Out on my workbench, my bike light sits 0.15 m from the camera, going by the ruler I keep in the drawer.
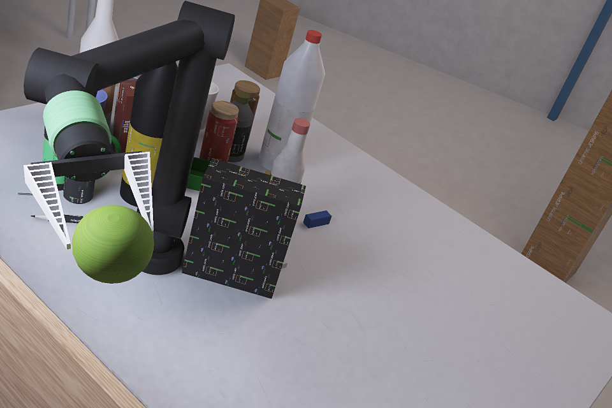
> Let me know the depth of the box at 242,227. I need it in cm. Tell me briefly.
About 116.6 cm from the camera.
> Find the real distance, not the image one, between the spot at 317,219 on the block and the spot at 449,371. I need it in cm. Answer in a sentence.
They're about 40.1 cm apart.
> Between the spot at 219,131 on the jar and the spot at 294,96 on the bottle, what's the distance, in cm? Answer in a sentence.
My estimate is 16.8 cm.
